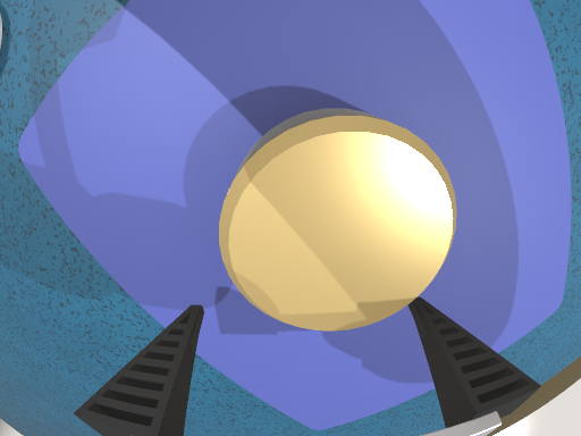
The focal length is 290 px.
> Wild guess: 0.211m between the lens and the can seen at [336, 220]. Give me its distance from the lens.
about 0.086m
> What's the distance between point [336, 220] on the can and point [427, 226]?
about 0.032m
